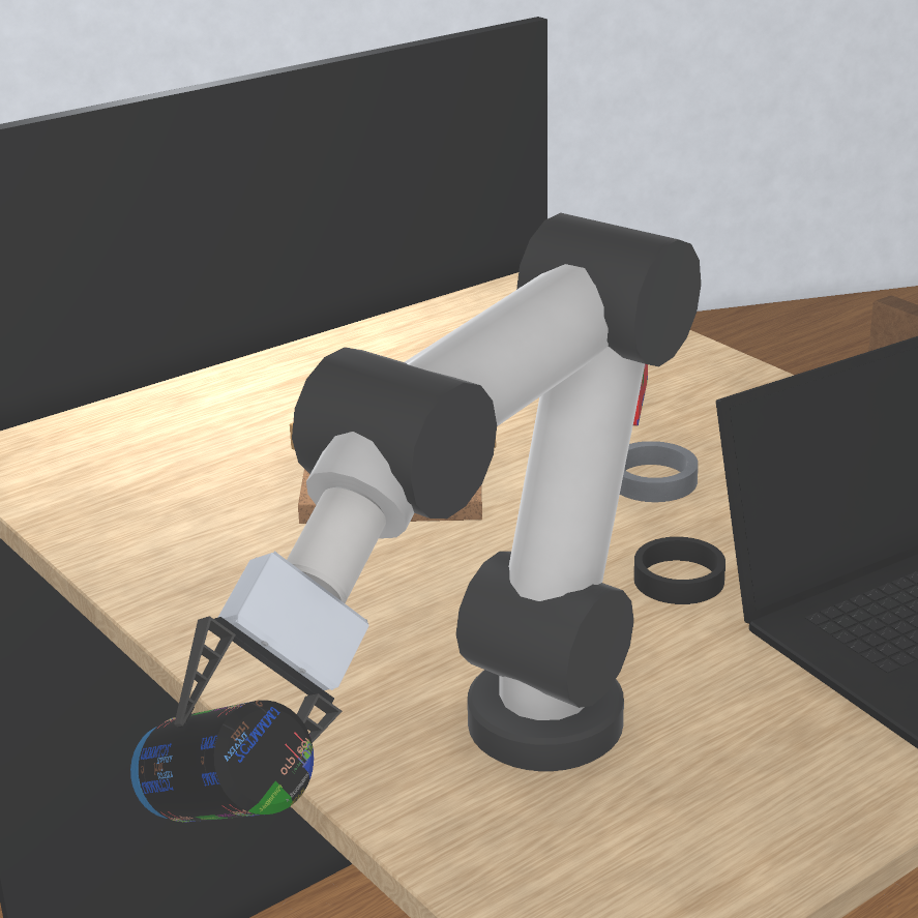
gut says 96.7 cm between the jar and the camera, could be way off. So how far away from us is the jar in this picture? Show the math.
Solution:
True size ≈ 6.9 cm
Edges: (216, 708), (227, 818)
Size in the image = √((227 - 216)² + (818 - 708)²) = 111 px
Focal length ≈ 1700 px
Depth = focal length · true size / size in the image = 1700 · 6.9 / 111 = 105.7 cm
